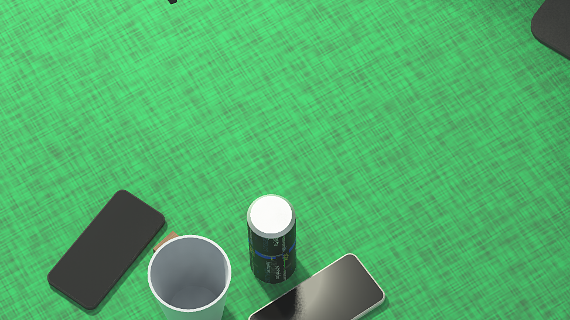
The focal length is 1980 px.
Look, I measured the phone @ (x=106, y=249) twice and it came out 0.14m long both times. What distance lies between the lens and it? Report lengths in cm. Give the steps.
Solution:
Real size = 14.0 cm (given)
Opposite edges: (67, 296), (144, 202)
Apparent size = √((144 - 67)² + (296 - 202)²) = 122 px
Distance = focal length · real size / apparent size = 1980 · 14.0 / 122 = 227.2 cm
